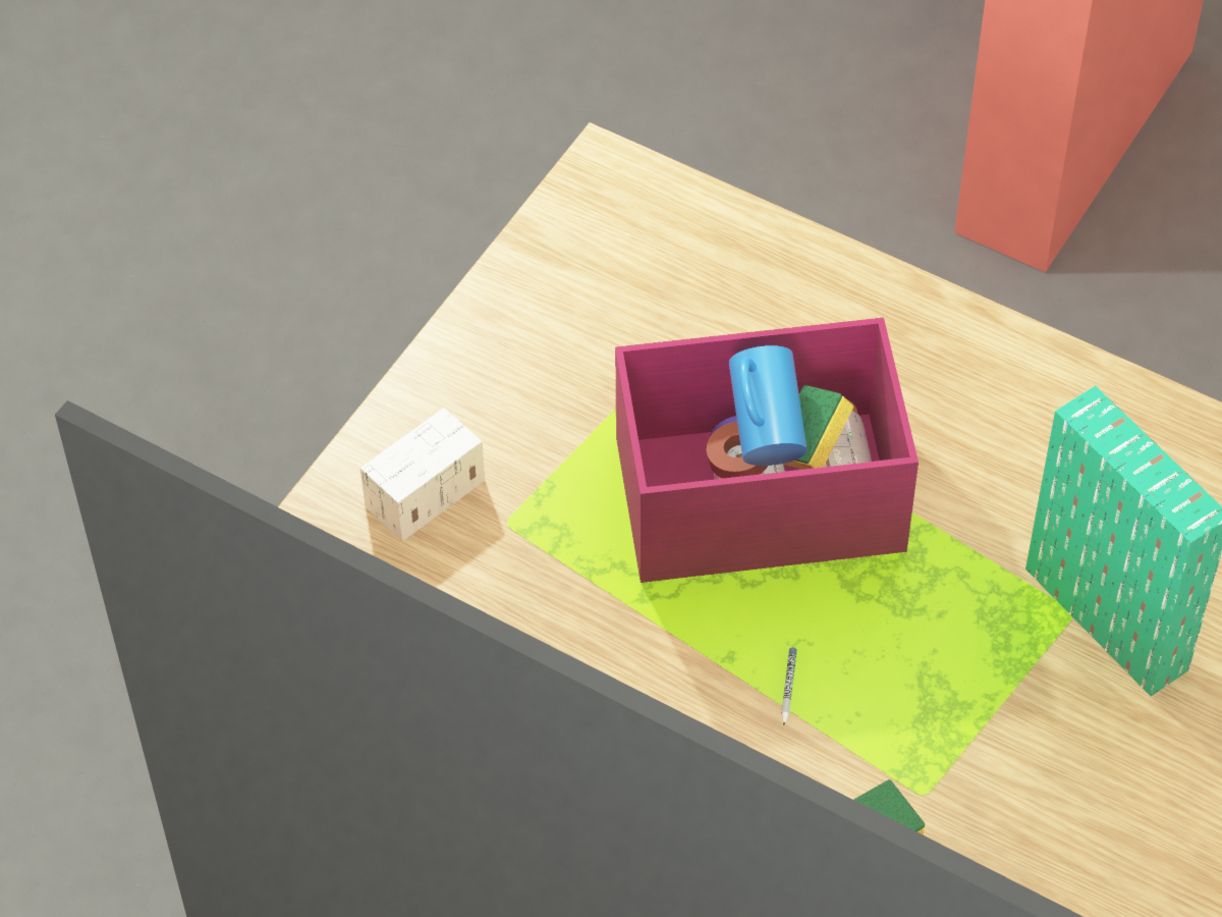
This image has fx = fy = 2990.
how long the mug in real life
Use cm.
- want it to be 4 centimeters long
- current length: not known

13 centimeters

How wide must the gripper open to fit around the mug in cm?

7 centimeters

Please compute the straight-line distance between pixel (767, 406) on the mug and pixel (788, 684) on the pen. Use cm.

30 centimeters

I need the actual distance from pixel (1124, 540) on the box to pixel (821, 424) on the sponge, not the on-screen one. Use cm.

37 centimeters

